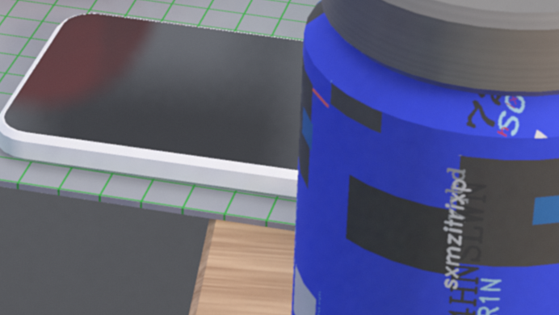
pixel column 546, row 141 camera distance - 15.1 inches
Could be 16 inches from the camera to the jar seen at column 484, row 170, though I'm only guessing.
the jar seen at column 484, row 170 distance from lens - 15.2 inches
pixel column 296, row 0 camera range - 27.7 inches
